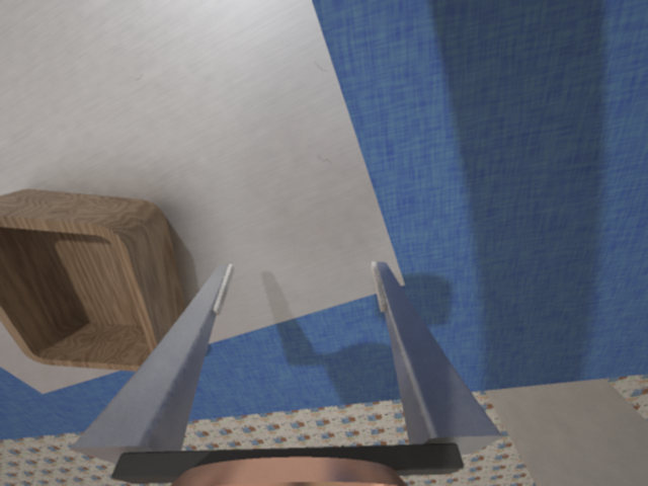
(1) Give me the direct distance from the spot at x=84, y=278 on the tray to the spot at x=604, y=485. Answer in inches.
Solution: 71.1 inches.
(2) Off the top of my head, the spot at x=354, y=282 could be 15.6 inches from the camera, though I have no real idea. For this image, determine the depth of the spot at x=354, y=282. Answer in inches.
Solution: 7.6 inches.
